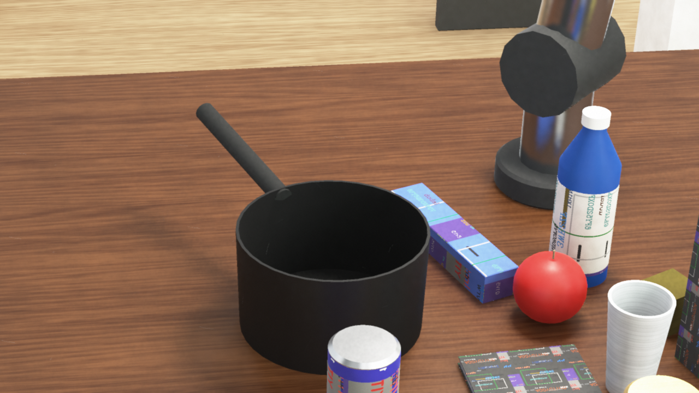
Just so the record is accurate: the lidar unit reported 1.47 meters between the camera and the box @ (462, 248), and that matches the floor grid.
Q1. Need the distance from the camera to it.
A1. 1.47 meters

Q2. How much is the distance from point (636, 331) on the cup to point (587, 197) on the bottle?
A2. 0.19 meters

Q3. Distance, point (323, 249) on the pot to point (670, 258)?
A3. 0.36 meters

